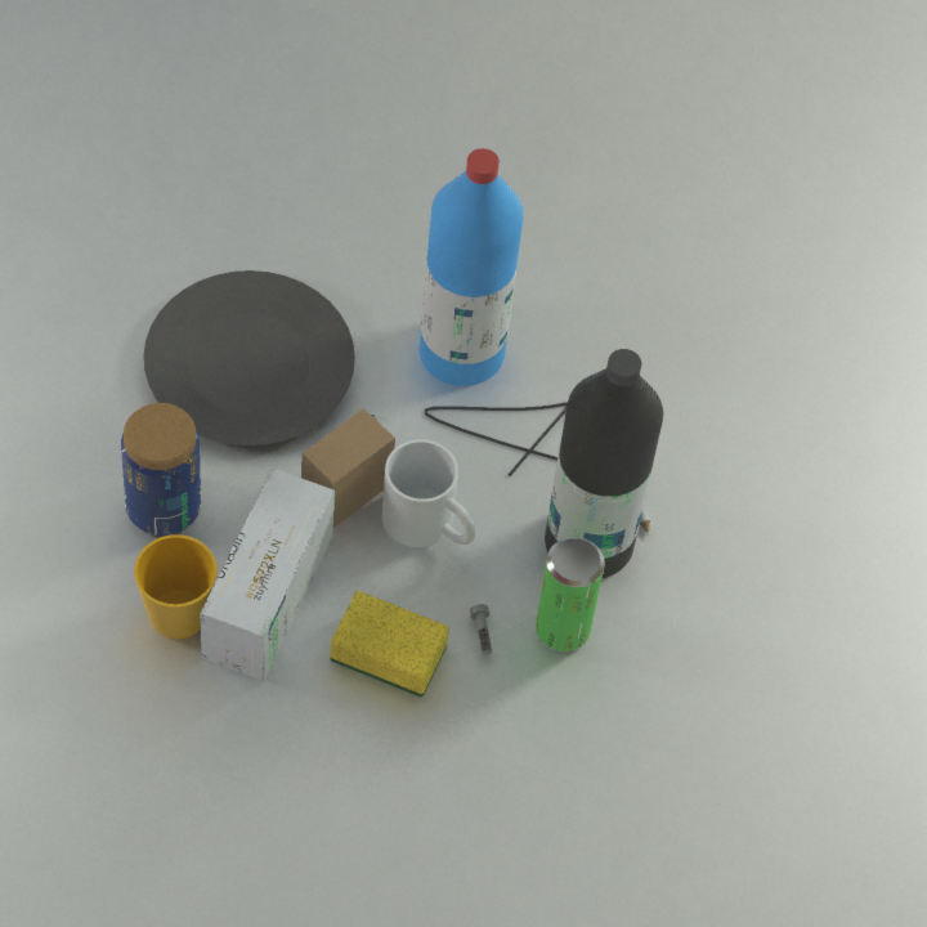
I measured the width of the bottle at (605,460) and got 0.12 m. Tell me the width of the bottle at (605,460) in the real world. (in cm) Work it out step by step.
Real size = 12.0 cm (from the question)
No estimate is needed, so the answer is 12.0 cm.
